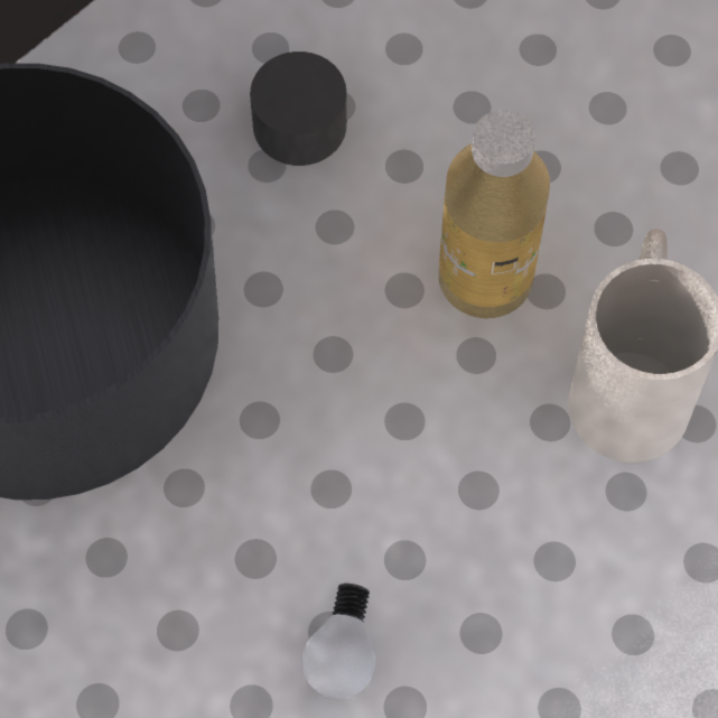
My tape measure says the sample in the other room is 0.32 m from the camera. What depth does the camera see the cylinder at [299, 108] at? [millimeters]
1146 millimetres
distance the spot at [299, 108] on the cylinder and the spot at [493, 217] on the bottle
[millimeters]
166 millimetres
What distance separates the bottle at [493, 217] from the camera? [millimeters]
1031 millimetres
